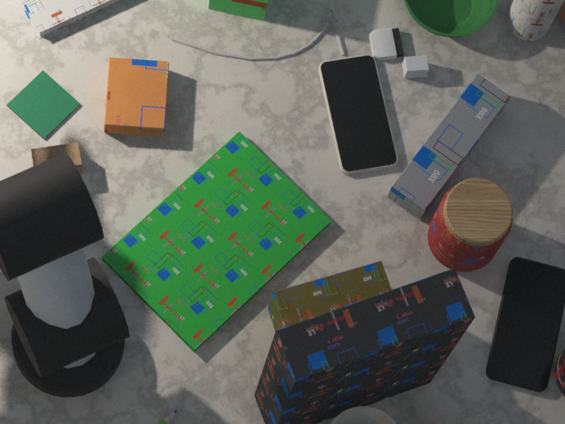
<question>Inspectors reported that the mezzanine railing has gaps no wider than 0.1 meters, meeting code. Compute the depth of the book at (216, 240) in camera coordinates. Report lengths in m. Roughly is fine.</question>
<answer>~2.3 meters</answer>
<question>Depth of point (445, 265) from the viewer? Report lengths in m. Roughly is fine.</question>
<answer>~2.3 meters</answer>
